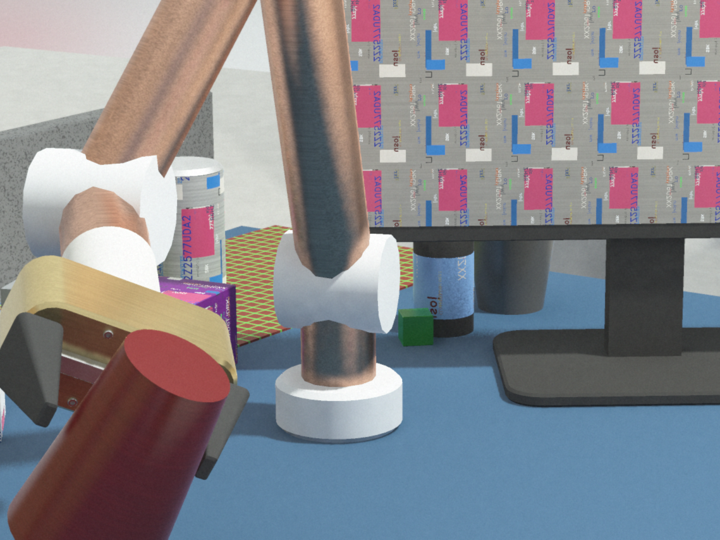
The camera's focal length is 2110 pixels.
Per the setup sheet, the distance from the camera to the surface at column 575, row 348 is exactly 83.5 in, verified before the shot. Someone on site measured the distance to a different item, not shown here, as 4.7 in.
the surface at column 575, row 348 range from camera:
83.5 in
